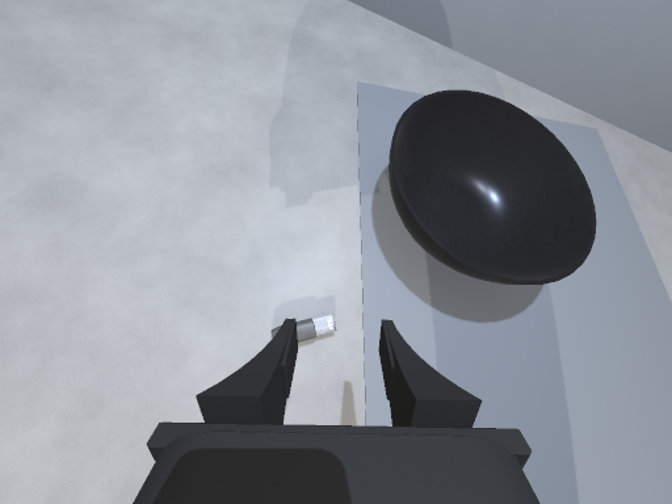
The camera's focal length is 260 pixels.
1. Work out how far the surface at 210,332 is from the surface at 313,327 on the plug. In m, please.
0.07 meters.
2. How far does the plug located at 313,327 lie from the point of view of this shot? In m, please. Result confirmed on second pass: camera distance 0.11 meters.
0.11 meters.
